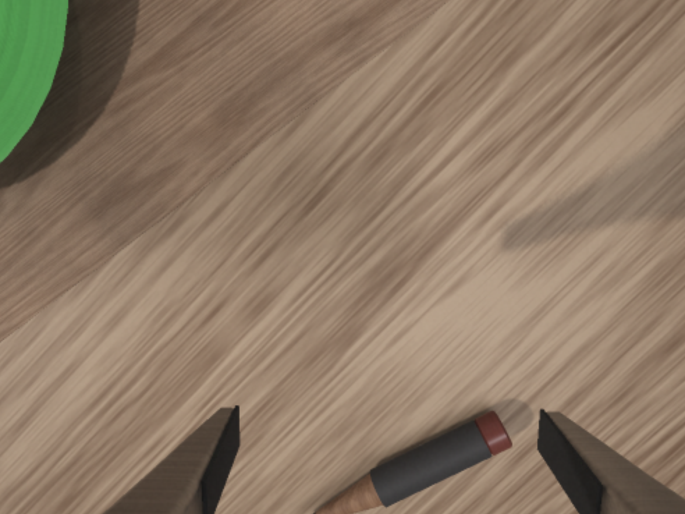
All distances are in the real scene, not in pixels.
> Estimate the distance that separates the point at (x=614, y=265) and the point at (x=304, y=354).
14.6 cm
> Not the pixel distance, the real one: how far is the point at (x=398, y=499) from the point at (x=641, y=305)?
14.1 cm
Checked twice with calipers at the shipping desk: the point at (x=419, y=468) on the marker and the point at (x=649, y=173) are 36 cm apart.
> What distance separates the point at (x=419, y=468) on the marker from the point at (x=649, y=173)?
36 cm
